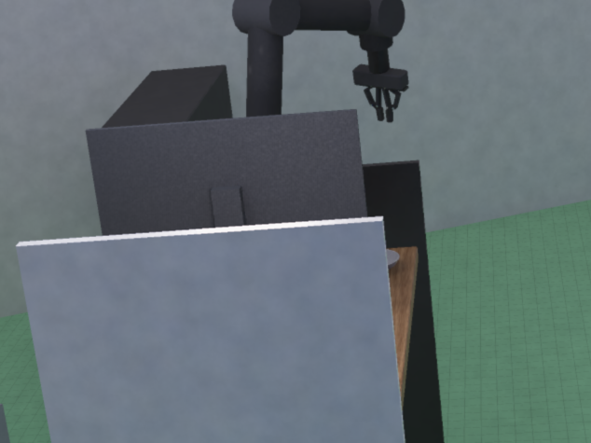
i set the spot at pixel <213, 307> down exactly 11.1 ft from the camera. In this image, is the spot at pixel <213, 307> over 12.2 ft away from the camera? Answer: no
